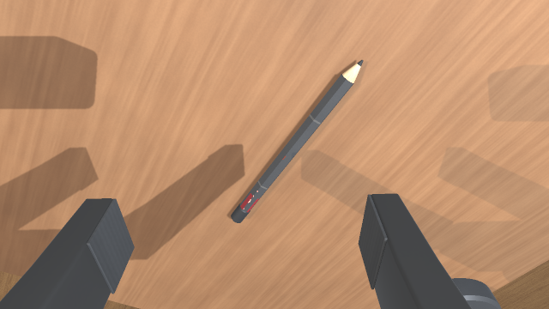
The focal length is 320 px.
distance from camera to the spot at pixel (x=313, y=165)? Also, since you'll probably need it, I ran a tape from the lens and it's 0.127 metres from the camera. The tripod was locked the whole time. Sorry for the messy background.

0.127 metres

